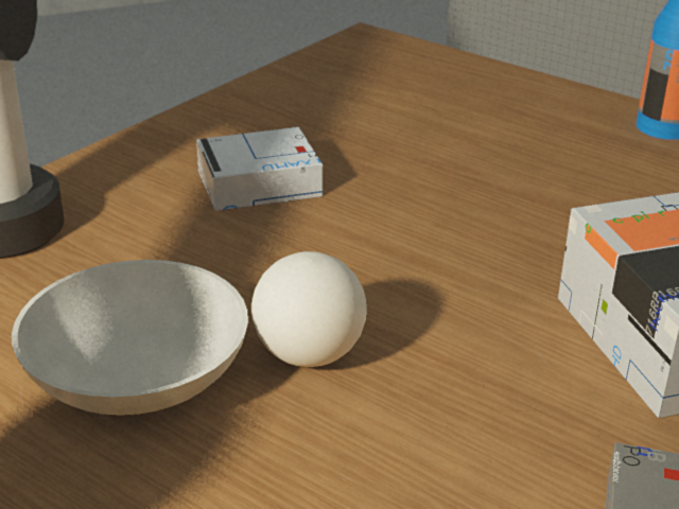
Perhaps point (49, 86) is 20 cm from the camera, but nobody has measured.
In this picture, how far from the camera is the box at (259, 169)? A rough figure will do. Maybe 78 cm.
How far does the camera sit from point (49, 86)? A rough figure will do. Somewhere near 293 cm.
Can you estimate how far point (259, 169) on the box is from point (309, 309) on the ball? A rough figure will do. Straight line: 22 cm.
